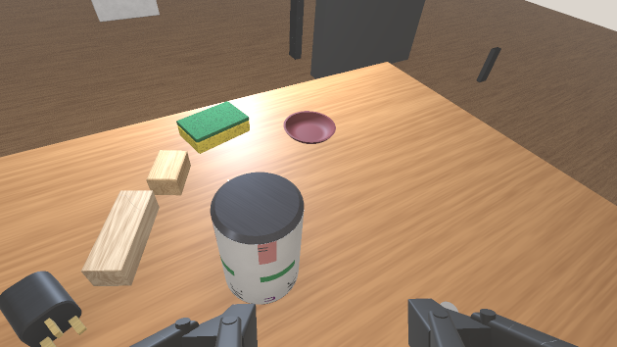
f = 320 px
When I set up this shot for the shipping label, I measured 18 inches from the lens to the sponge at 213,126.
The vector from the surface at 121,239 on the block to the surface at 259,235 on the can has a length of 6.6 inches.
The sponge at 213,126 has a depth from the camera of 18 inches.
